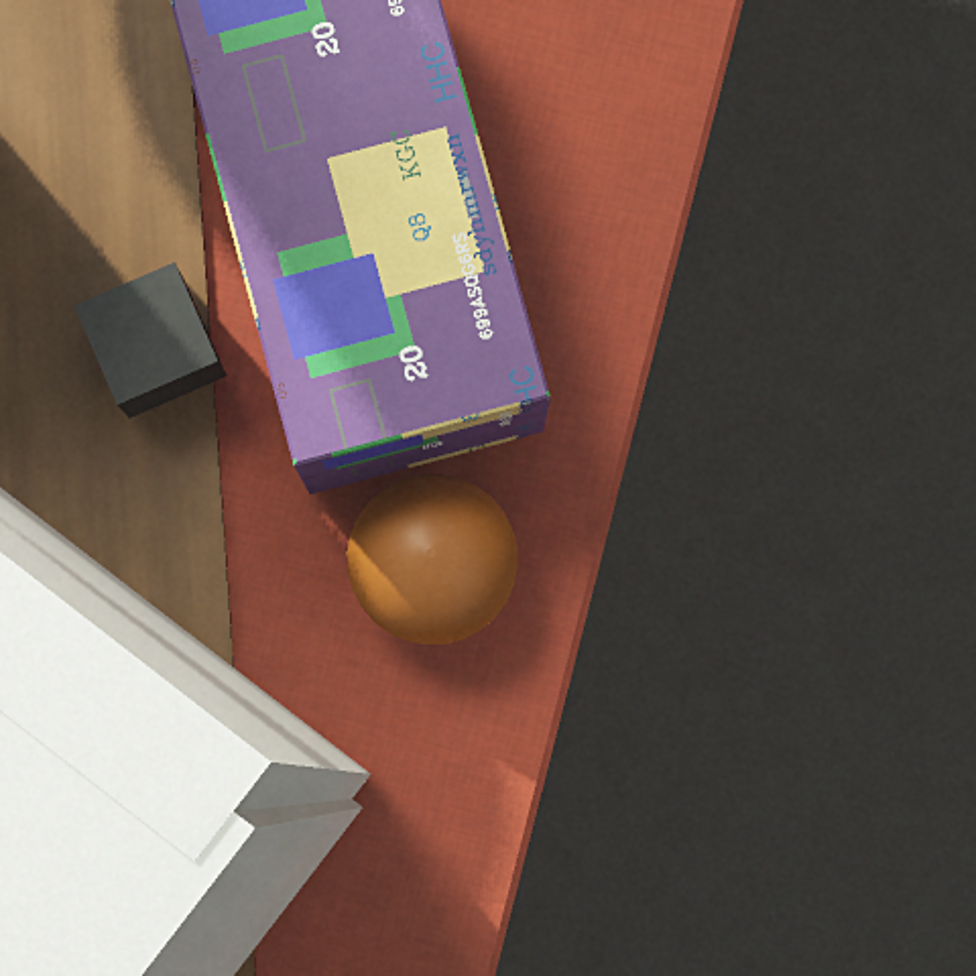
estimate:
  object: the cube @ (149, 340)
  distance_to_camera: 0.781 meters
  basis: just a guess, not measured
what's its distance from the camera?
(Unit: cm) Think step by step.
Physical size ≈ 2.7 cm
Endpoints: (100, 362), (199, 319)
Size in the image = √((199 − 100)² + (362 − 319)²) = 108 px
Focal length ≈ 2960 px
Depth = focal length × physical size / size in the image = 2960 × 2.7 / 108 = 74.0 cm
